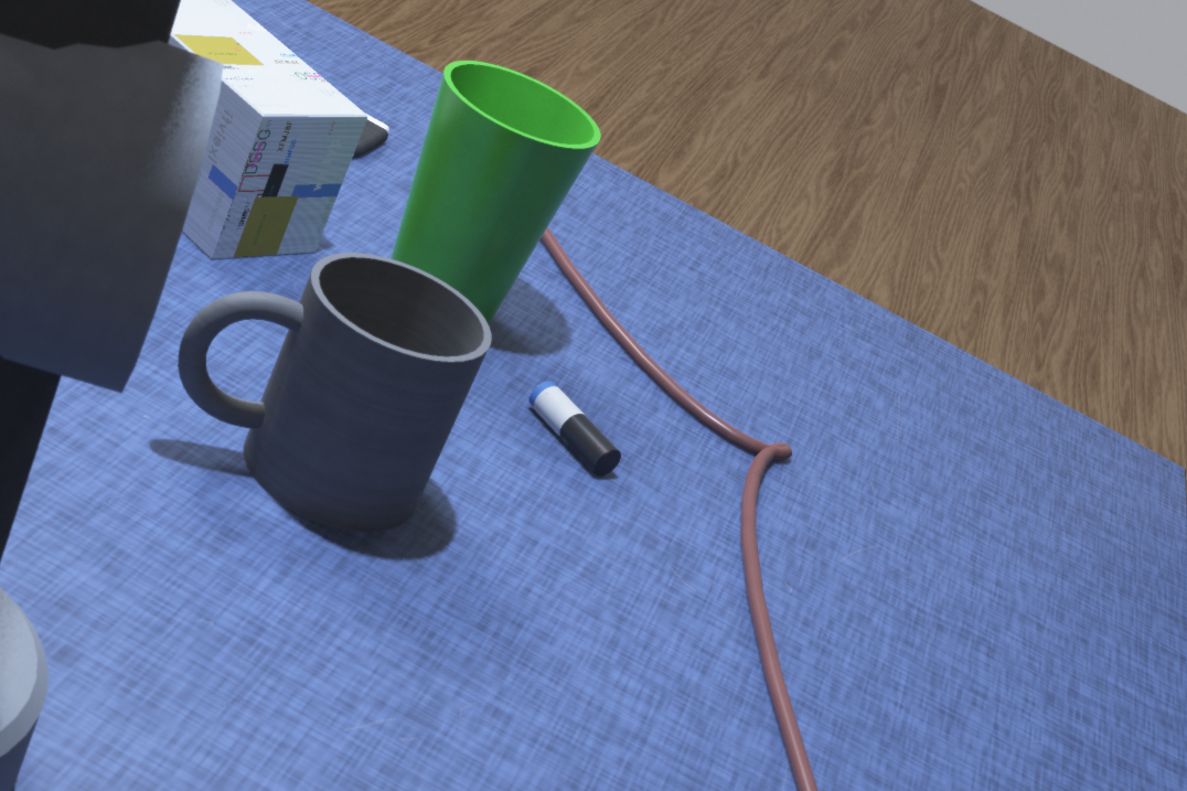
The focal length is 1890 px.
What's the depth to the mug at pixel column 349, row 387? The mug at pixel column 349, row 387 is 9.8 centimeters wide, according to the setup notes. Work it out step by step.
Physical span ≈ 9.8 cm (from the question)
Edges: (195, 316), (449, 432)
Span in pixels = sqrt((449 - 195)^2 + (432 - 316)^2) = 279 px
Depth = focal length * physical span / span in pixels = 1890 * 9.8 / 279 = 66.4 cm
